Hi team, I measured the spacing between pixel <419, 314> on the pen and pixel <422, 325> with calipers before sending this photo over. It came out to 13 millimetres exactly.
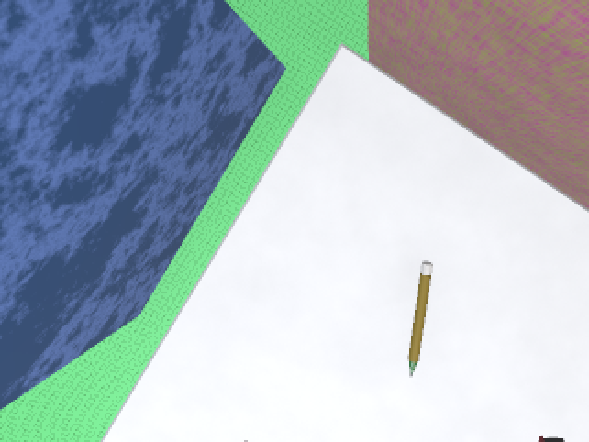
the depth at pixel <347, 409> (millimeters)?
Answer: around 517 millimetres
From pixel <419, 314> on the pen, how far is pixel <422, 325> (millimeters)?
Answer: 13 millimetres
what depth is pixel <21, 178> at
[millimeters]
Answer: around 685 millimetres
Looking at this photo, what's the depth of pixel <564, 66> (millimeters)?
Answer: around 365 millimetres
